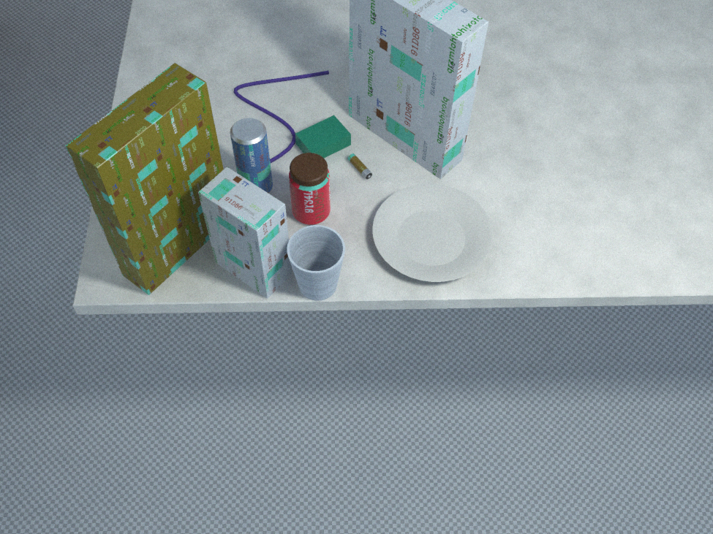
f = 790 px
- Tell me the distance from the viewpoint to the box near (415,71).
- It's 1.151 m away.
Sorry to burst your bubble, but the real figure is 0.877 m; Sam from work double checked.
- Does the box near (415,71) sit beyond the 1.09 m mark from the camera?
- no
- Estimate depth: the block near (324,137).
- Depth: 0.985 m.
